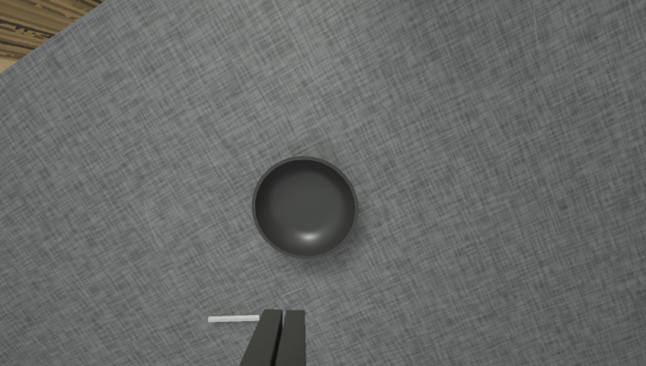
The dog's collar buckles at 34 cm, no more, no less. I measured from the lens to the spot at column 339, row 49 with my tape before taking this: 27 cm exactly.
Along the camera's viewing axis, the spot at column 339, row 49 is 27 cm out.
